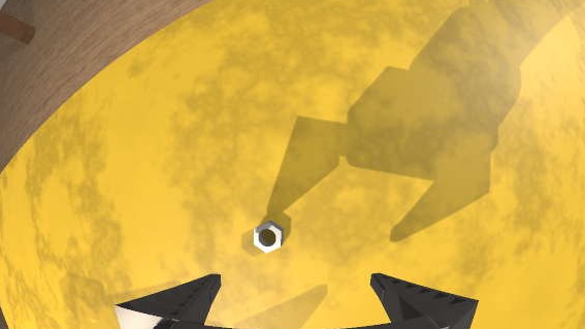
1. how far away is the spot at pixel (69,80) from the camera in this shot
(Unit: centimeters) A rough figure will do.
About 103 cm.
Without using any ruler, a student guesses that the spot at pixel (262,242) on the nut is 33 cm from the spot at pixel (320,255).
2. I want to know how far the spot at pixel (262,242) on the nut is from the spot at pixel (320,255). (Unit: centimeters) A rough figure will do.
About 4 cm.
